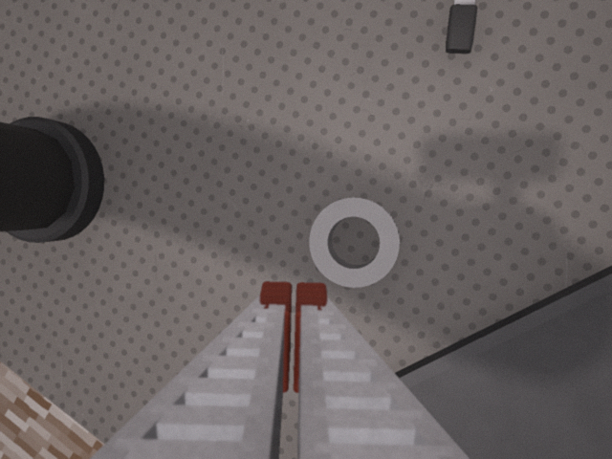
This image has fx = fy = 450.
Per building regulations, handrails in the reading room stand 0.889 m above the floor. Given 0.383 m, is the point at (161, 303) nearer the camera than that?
yep
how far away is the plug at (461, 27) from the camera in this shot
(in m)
about 0.264 m
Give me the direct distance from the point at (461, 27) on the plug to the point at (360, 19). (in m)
about 0.062 m
